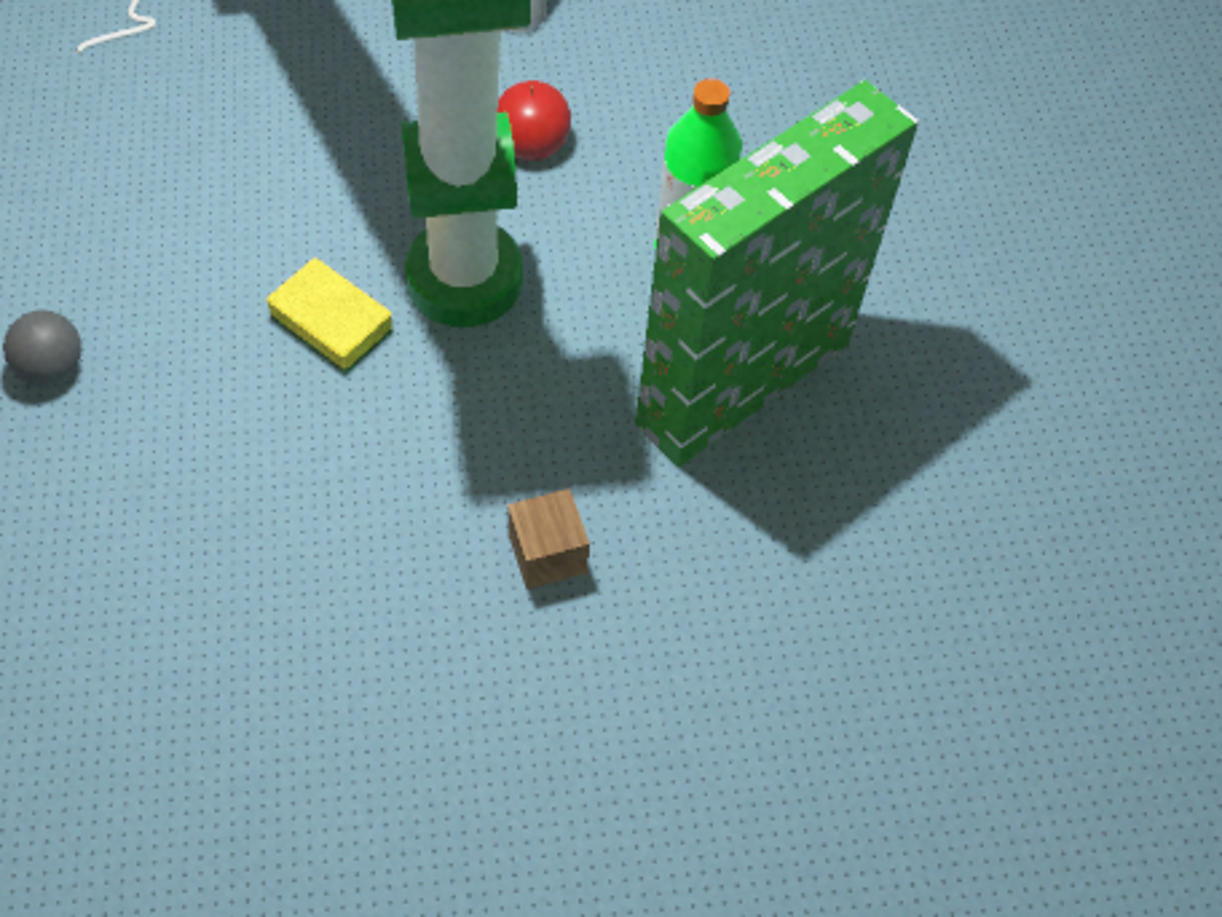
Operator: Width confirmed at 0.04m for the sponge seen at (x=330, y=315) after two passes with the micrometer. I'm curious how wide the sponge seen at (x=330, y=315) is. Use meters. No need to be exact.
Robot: 0.04m
